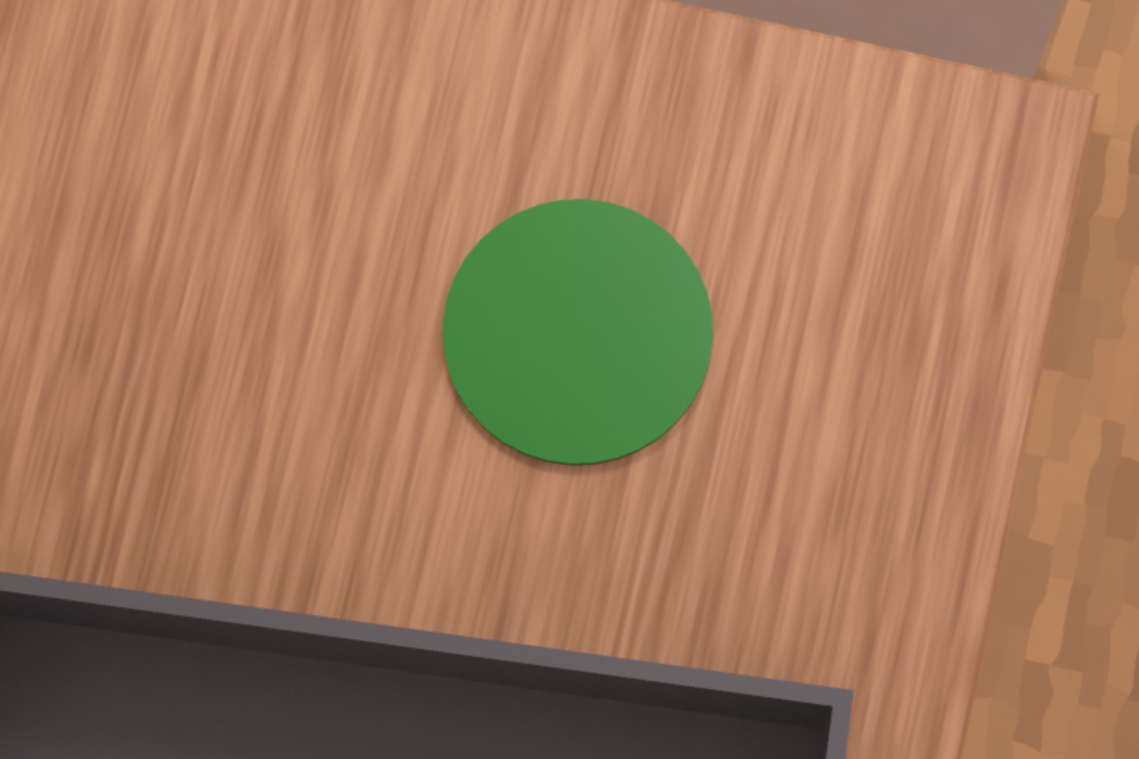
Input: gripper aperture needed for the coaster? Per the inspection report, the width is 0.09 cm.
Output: Roughly 0.09 m. The 0.09 cm figure must have the wrong number or unit.
